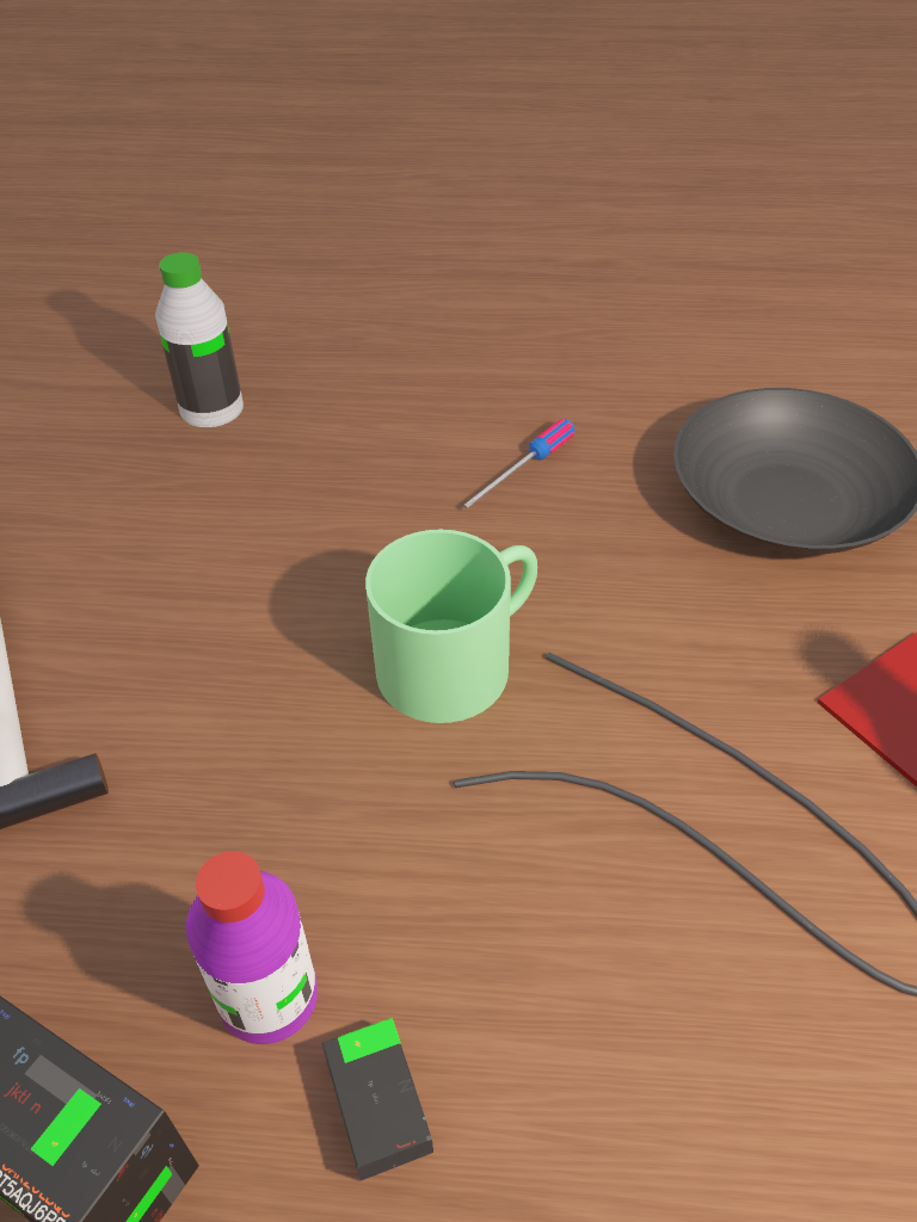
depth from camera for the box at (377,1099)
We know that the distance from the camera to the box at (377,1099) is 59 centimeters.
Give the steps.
Distance ≈ 59.0 cm (given)
Answer: 59.0 cm
